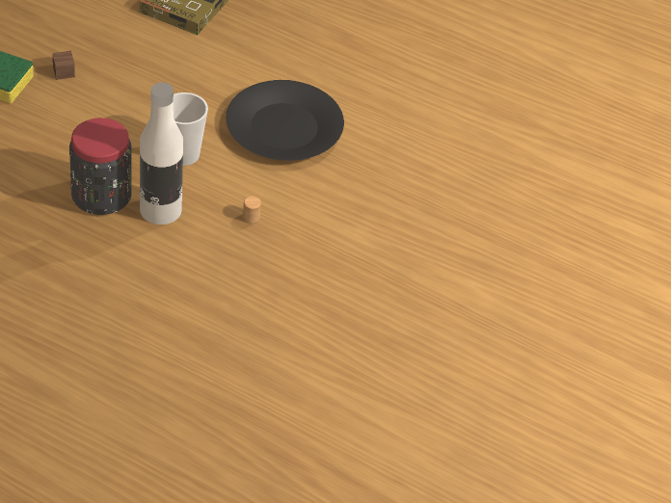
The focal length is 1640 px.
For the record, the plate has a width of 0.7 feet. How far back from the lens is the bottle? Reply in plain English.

8.8 feet.

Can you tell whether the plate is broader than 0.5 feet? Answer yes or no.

Yes.

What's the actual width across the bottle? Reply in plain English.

0.2 feet

